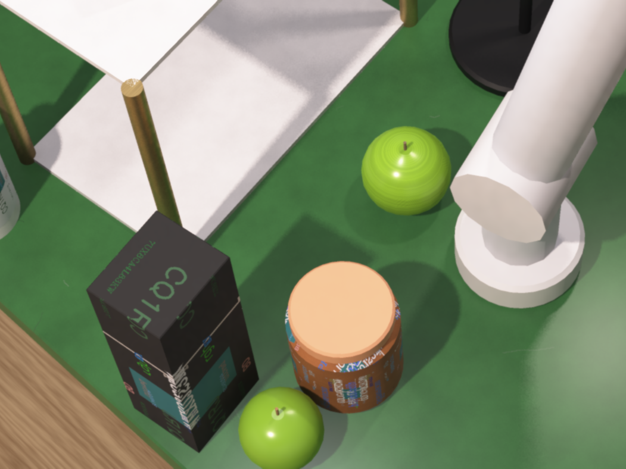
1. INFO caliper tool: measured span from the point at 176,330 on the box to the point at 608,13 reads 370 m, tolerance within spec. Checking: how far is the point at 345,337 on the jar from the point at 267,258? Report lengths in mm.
175 mm
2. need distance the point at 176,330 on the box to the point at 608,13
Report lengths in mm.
That 370 m doesn't fit this picture. I'd estimate 368 mm.
